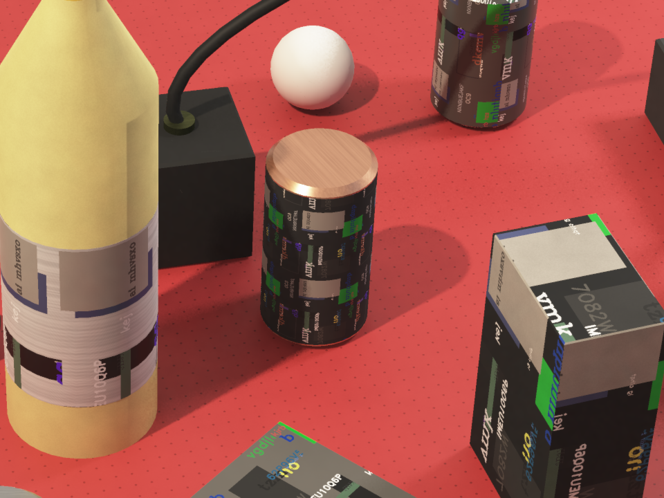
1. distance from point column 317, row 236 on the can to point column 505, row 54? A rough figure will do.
0.3 m
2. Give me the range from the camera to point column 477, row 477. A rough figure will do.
1.5 m
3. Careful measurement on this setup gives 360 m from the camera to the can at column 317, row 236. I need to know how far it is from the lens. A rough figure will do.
I think there's been a mix-up: it looks like 1.5 m, not 360 m.
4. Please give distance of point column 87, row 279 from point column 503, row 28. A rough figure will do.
0.4 m
